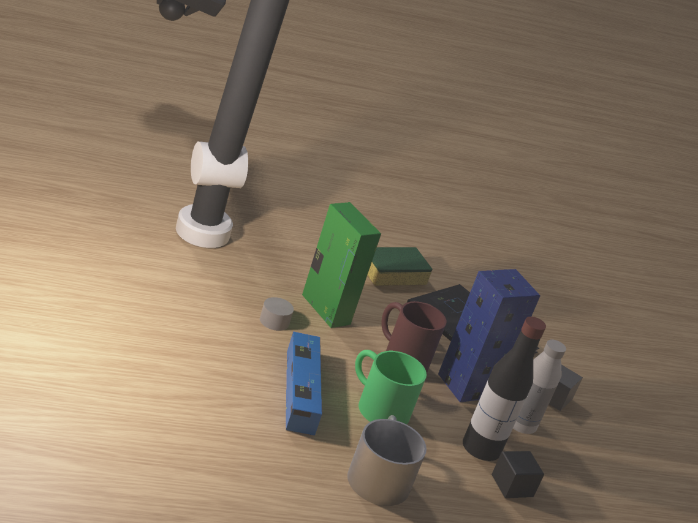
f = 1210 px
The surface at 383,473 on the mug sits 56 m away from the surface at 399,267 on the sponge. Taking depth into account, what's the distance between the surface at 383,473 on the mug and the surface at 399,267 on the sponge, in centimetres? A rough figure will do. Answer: About 56 cm, going by the photo. Is 56 m a typo?
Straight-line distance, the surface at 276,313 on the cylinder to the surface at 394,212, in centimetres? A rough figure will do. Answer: Roughly 52 cm in a straight line.
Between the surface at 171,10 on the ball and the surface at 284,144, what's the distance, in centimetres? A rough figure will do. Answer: About 34 cm, straight-line.
